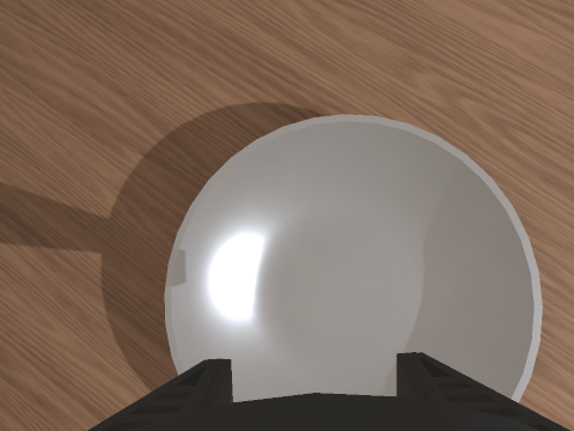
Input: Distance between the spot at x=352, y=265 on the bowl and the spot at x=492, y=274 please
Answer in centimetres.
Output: 6.2
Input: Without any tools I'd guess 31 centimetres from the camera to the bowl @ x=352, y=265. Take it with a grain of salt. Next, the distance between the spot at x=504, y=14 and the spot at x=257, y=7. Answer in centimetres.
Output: 12.3
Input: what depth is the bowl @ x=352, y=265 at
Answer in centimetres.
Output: 22.1
